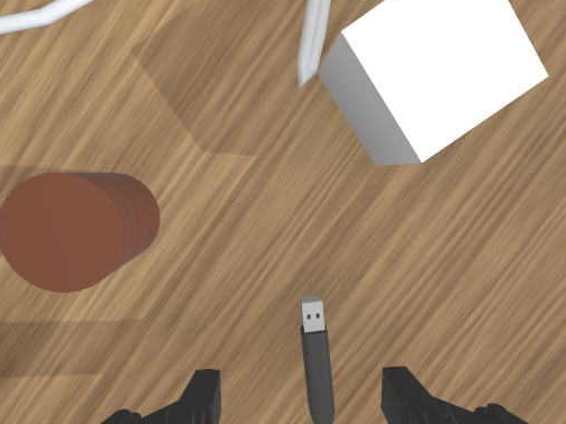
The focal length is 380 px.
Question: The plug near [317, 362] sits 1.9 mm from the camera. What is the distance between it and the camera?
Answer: That 1.9 mm doesn't fit this picture. I'd estimate 144 mm.

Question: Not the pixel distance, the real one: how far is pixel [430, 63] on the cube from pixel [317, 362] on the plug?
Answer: 110 mm.

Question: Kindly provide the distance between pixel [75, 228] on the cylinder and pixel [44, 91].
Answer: 67 mm.

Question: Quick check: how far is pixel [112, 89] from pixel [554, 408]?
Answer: 227 mm.

